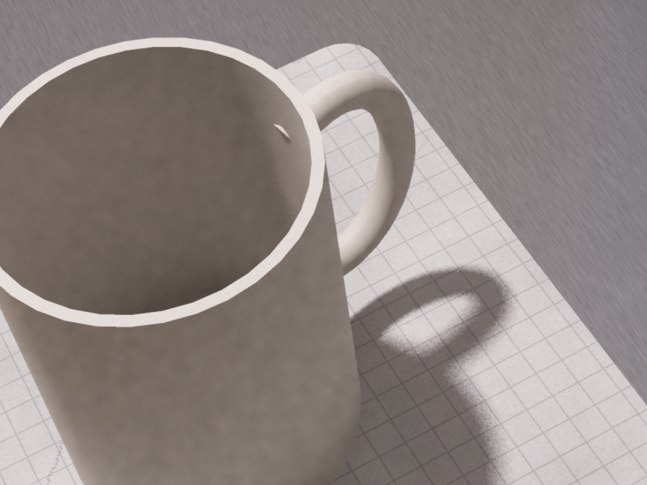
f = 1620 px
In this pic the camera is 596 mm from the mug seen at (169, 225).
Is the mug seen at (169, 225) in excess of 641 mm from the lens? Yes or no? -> no
